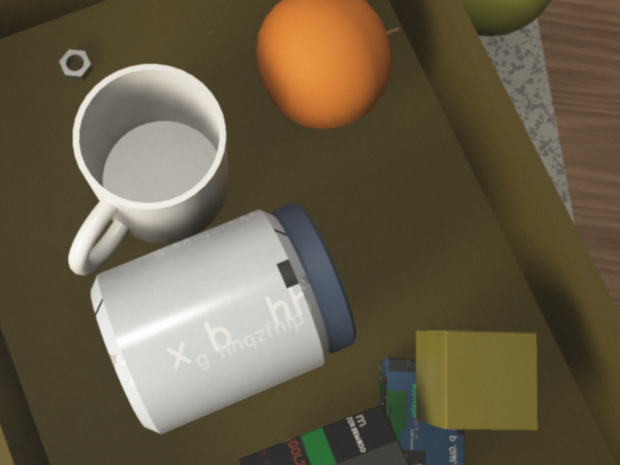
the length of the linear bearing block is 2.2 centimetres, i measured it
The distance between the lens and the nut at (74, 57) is 51.7 centimetres.
